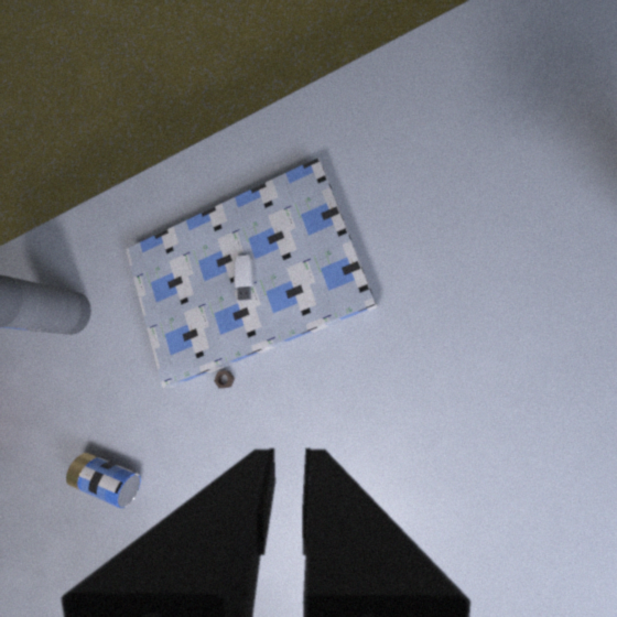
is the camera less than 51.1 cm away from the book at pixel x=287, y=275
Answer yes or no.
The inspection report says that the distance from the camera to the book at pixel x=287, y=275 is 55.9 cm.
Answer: No
